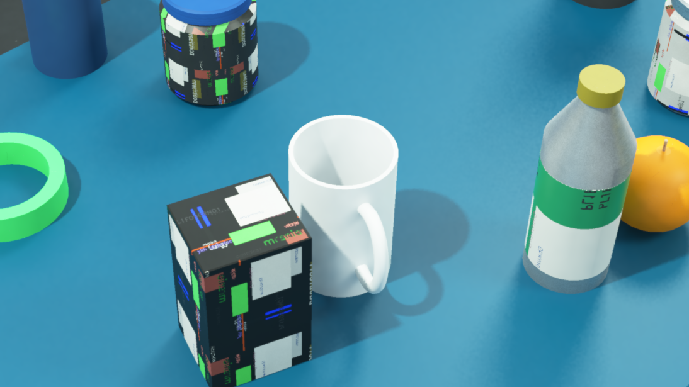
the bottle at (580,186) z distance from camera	91 cm
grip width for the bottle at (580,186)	6 cm
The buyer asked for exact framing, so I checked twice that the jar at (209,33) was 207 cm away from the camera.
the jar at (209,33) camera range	207 cm
